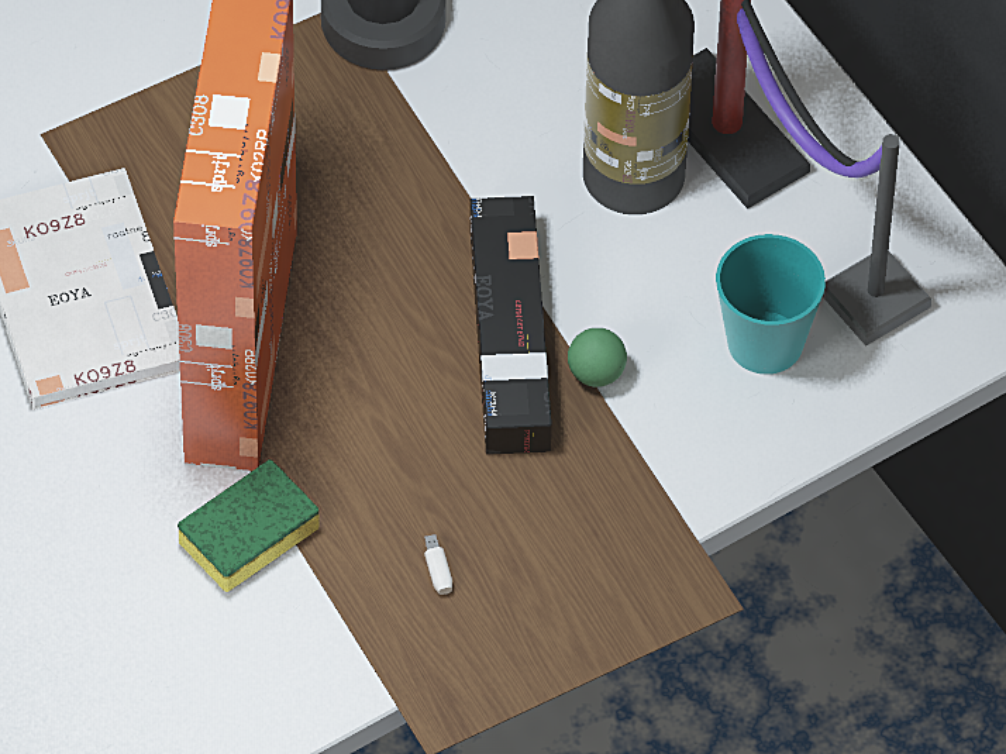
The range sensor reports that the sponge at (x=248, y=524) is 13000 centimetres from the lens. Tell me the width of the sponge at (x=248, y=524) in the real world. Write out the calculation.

13000 centimetres can't be right, so I'll go by the picture.
Distance from the camera ≈ 498.8 cm
Edge pixels: (224, 491), (272, 559)
Span in pixels = √((272 - 224)² + (559 - 491)²) = 83 px
Focal length ≈ 7050 px
Physical span = distance from the camera · span in pixels / focal length = 498.8 · 83 / 7050 = 5.9 cm
